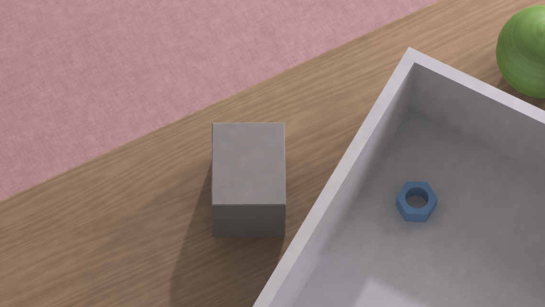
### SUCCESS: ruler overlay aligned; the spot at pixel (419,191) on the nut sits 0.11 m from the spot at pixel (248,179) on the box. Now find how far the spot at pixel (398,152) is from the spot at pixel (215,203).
roughly 0.13 m

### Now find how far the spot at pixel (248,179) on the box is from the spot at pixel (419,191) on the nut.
0.11 m

